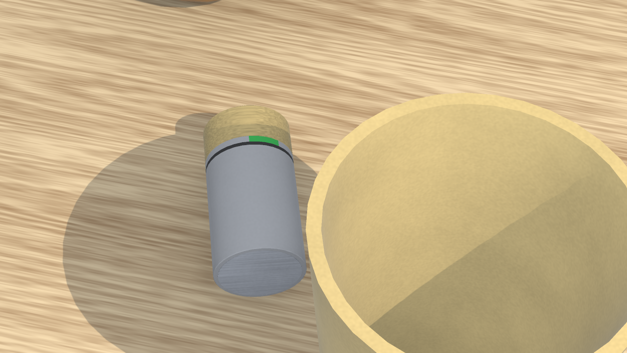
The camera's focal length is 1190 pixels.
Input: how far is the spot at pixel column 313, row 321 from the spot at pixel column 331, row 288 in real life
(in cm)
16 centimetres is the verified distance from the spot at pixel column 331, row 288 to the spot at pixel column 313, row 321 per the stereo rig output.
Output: 16 centimetres.
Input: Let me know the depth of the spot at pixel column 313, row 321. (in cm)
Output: Approximately 47 centimetres.
